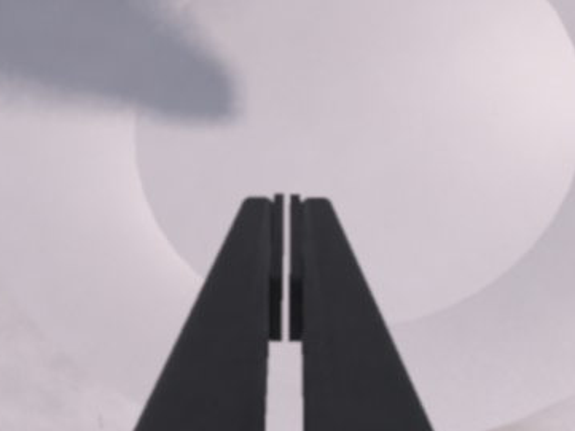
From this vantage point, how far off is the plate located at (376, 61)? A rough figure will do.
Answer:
Depth: 16 cm.
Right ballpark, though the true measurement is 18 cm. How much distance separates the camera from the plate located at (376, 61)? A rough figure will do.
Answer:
According to the information above, 18 cm.
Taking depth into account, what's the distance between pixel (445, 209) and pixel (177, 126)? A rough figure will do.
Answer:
It comes to 9 cm.
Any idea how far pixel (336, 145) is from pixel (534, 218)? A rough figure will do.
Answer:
Straight line: 7 cm.
